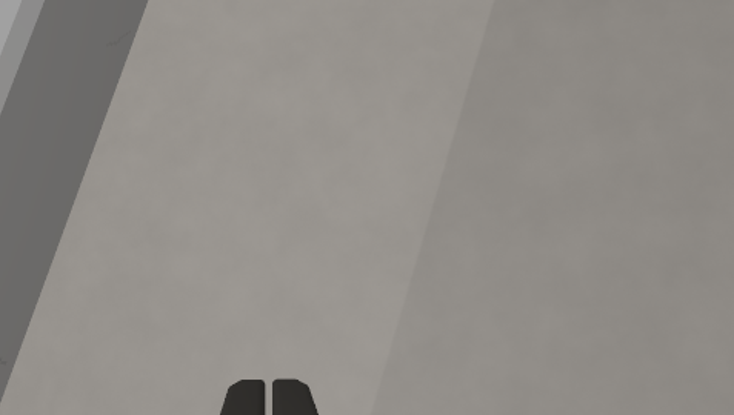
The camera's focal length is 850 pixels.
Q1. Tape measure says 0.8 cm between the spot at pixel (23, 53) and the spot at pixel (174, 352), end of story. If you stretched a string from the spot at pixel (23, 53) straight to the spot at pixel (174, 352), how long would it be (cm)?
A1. That 0.8 cm doesn't fit this picture. I'd estimate 93.6 cm.

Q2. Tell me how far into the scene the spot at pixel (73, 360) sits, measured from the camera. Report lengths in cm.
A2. 102.9 cm

